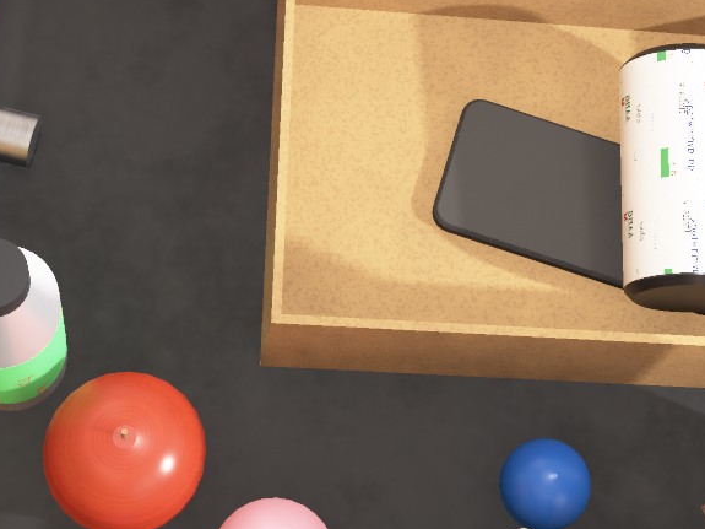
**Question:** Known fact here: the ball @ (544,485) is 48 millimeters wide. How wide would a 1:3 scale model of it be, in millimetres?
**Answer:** That comes to 16 millimeters.

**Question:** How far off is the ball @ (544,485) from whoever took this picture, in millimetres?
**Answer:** Depth: 884 millimeters.

